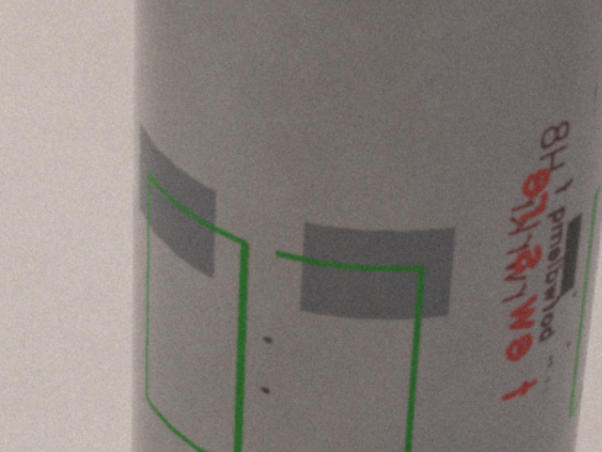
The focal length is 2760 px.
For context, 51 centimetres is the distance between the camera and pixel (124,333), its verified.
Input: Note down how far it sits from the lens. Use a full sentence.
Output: Along the camera's viewing axis, pixel (124,333) is 51 centimetres out.
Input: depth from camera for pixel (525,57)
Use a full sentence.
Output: Seen from the camera, pixel (525,57) lies at a depth of 34.9 centimetres.
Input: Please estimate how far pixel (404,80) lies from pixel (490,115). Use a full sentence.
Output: Taking depth into account, pixel (404,80) and pixel (490,115) are 1.3 centimetres apart.
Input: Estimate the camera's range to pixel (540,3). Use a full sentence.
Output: Pixel (540,3) sits 34.6 centimetres from the camera.
